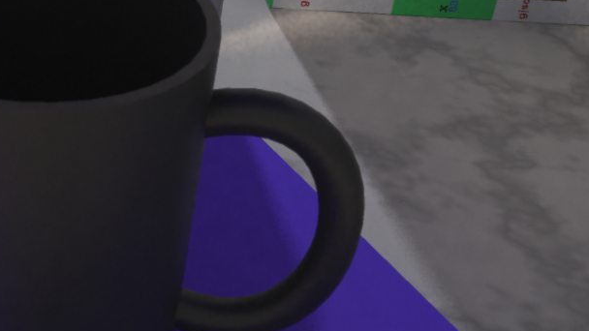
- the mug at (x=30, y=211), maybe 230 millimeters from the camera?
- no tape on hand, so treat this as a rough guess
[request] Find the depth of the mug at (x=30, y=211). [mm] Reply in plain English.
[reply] The range from the camera to the mug at (x=30, y=211) is 249 millimeters.
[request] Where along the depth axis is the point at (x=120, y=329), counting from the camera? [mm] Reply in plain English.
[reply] The distance from the camera to the point at (x=120, y=329) is 278 millimeters.
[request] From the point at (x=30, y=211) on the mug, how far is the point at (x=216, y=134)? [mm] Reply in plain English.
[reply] The straight-line distance between the point at (x=30, y=211) on the mug and the point at (x=216, y=134) is 48 millimeters.
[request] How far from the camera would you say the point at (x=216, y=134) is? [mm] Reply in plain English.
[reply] The point at (x=216, y=134) sits 280 millimeters from the camera.
